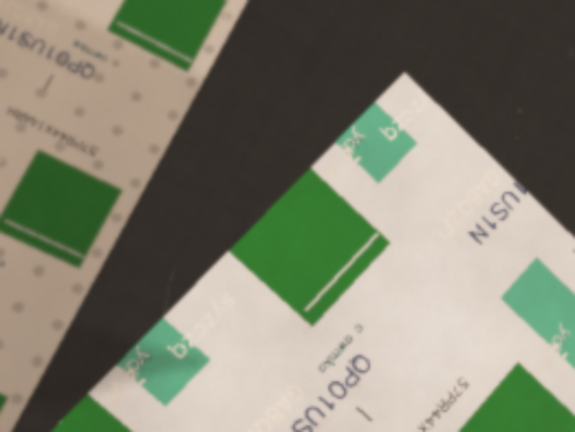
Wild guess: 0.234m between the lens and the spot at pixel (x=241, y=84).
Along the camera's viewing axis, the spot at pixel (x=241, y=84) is 0.285m out.
